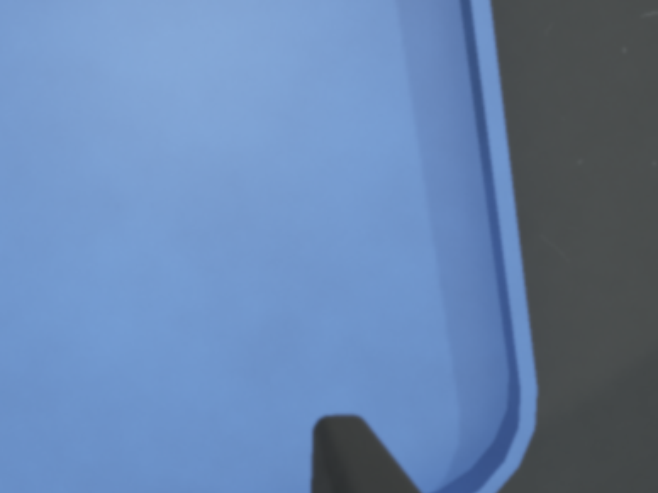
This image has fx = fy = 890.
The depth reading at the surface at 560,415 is 34.2 centimetres.
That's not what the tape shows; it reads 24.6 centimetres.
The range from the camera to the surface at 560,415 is 24.6 centimetres.
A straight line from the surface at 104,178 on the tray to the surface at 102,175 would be 0.1 centimetres long.
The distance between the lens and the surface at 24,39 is 19.2 centimetres.
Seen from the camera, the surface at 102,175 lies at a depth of 20.5 centimetres.
